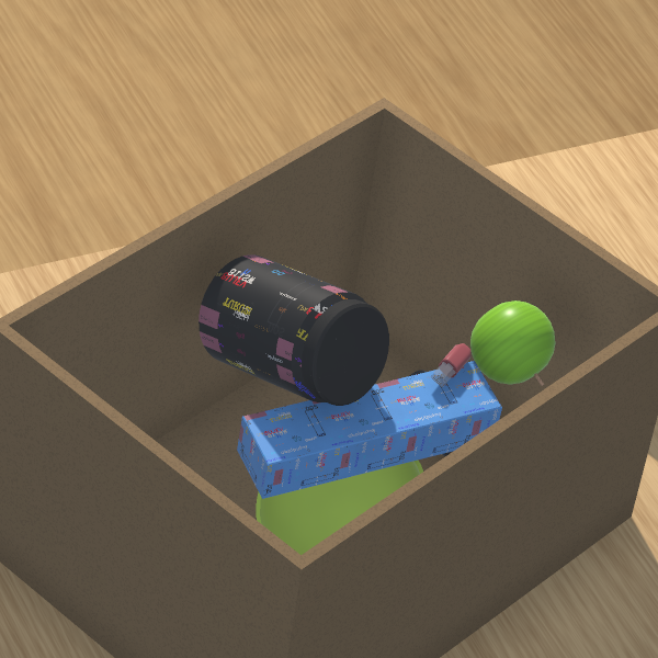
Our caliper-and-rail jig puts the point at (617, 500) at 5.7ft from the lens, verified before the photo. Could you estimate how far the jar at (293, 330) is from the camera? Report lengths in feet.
5.4ft
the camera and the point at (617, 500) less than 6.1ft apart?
yes
